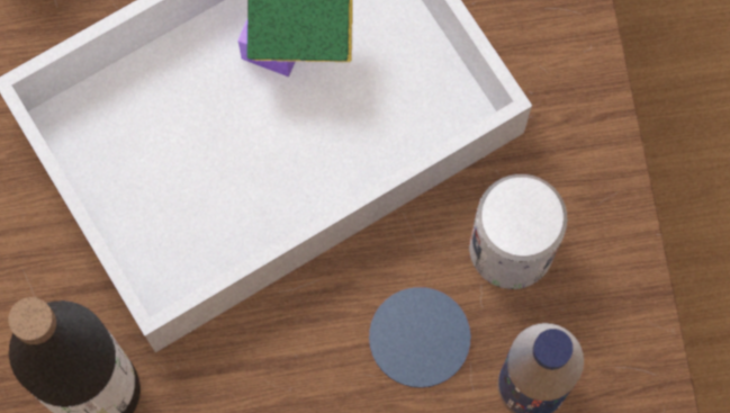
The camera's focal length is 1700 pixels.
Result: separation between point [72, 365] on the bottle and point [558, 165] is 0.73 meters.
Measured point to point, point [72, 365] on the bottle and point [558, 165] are 0.73 meters apart.
